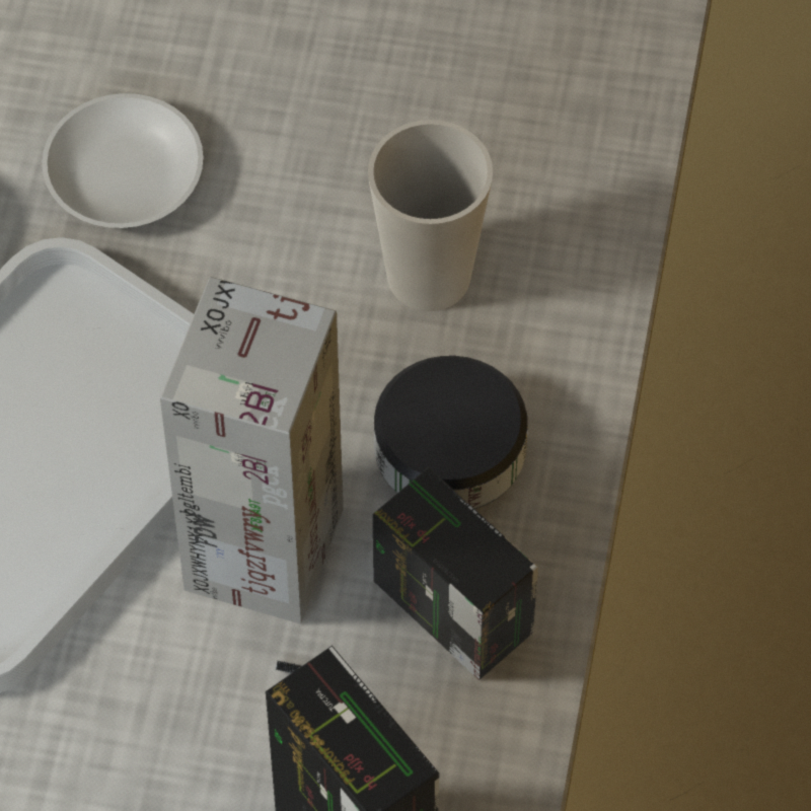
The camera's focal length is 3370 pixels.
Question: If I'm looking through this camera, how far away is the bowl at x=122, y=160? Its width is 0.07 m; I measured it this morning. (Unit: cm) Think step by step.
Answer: Physical size = 7.0 cm (as stated)
Opposite edges: (43, 160), (202, 160)
Size in the image = 202 − 43 = 159 px
Distance = focal length × physical size ÷ size in the image = 3370 × 7.0 ÷ 159 = 148.4 cm
